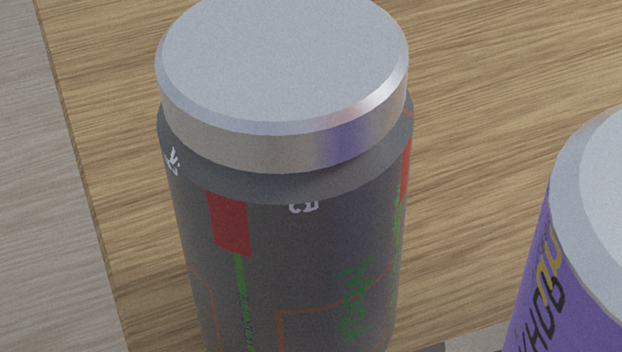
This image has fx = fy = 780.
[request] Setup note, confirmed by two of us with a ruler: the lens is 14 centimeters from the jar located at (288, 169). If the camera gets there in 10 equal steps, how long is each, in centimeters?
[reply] 1.4 centimeters
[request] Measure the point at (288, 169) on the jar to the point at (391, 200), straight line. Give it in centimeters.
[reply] 2.8 centimeters
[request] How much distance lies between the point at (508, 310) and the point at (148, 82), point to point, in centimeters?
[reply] 15.4 centimeters
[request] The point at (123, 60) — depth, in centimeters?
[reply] 30 centimeters
